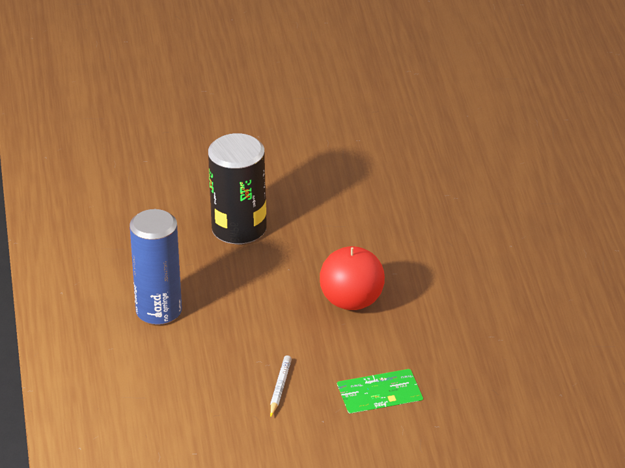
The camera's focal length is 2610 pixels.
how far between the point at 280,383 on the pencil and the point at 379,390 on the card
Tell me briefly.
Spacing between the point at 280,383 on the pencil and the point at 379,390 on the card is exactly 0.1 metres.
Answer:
Using the given value, 0.1 metres.
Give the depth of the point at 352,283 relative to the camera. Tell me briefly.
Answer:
It's 2.67 metres away.
